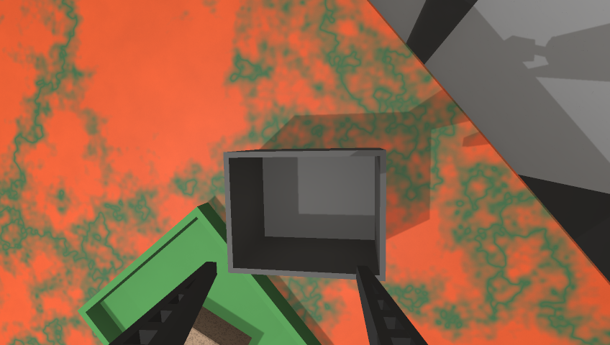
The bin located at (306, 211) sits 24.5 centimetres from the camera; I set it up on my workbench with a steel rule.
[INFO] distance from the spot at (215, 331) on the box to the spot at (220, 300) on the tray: 2.4 centimetres
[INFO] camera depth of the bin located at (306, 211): 24.5 centimetres
